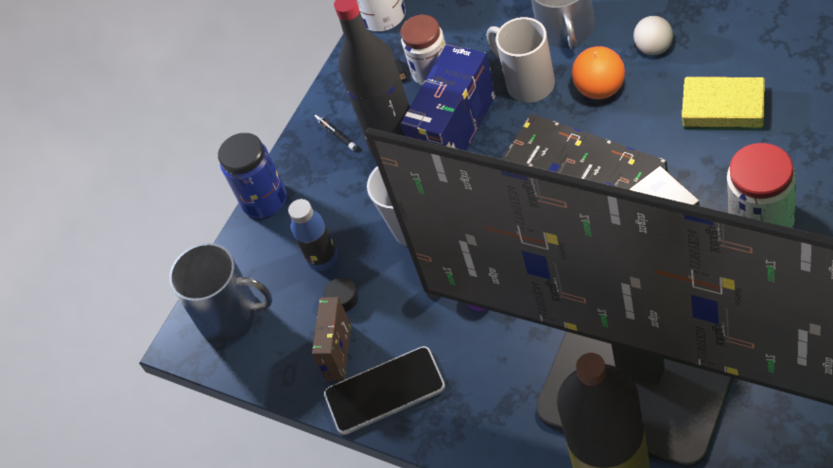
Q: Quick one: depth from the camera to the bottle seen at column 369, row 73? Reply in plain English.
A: Depth: 1.93 meters.
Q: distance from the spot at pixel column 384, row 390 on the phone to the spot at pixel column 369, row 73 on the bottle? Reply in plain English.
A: 0.42 meters
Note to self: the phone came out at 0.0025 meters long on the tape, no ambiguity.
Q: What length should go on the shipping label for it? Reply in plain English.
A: That 0.0025 meters doesn't fit this picture. I'd estimate 0.15 meters.
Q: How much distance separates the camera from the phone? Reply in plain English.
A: It's roughly 1.86 meters from the lens.
